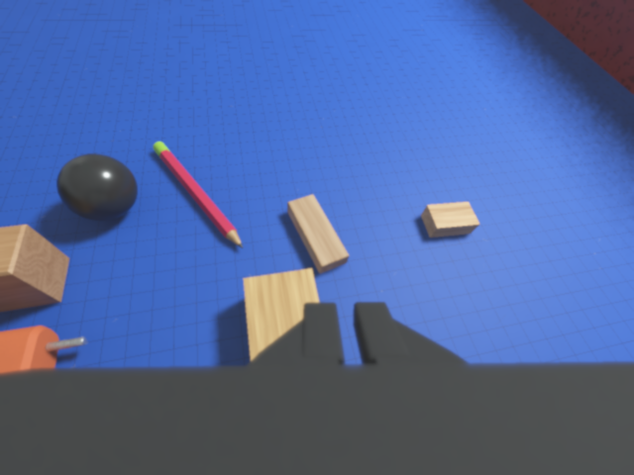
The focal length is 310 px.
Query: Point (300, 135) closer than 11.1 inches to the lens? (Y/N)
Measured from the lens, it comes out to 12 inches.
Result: N
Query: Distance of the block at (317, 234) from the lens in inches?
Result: 9.1 inches
